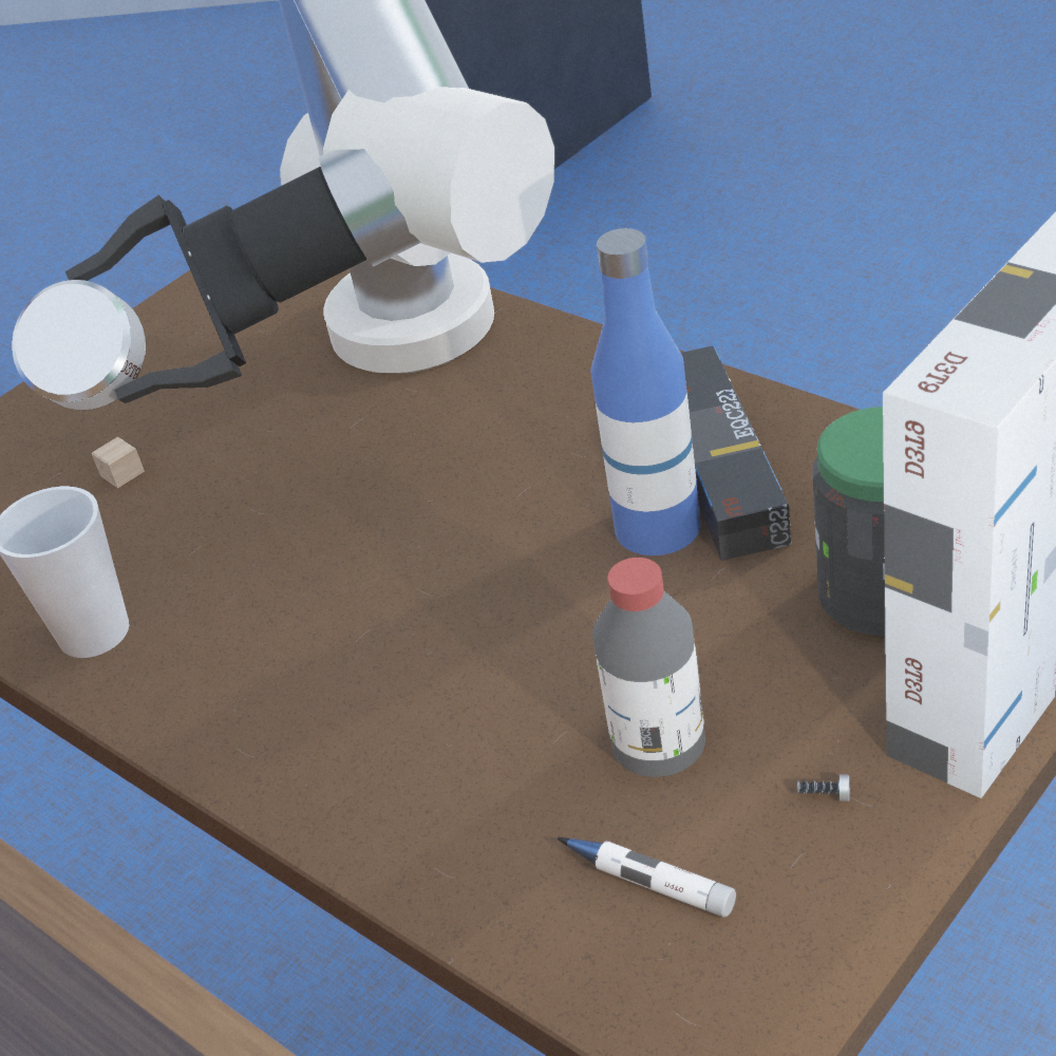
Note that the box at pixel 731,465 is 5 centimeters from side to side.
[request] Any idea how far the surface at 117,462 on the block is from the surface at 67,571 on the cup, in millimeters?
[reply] It comes to 211mm.
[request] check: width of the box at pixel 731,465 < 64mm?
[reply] yes
